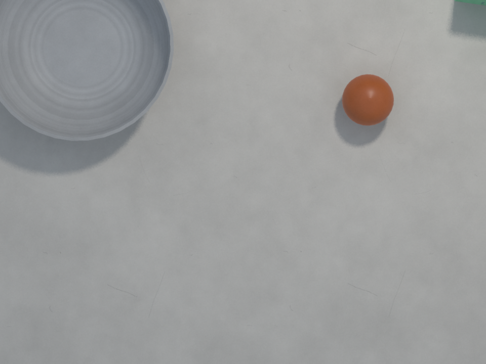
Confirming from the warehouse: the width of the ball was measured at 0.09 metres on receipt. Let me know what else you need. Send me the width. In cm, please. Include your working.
True size ≈ 9.0 cm, as given
So the width is 9.0 cm.
